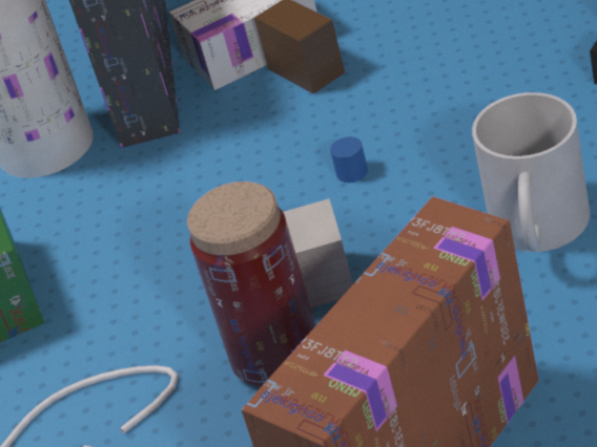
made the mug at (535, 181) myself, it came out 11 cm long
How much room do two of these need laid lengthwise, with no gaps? That comes to 22 cm.
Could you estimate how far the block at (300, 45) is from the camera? 126.1 cm from the camera.
